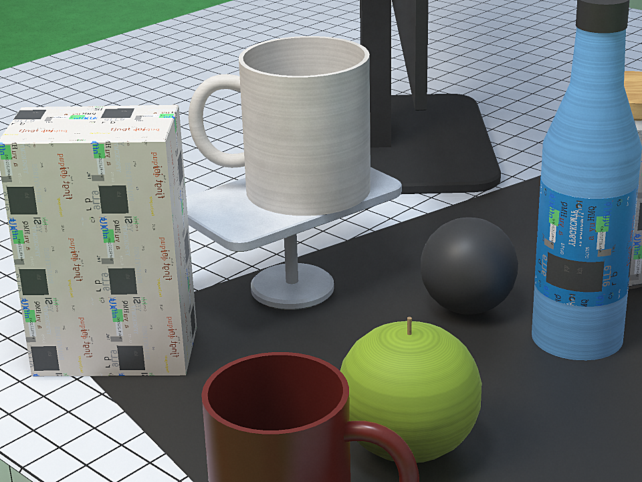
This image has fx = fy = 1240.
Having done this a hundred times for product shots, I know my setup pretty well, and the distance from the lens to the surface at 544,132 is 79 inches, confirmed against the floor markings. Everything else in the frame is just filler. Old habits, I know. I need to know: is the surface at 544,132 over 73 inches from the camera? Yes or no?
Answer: Yes
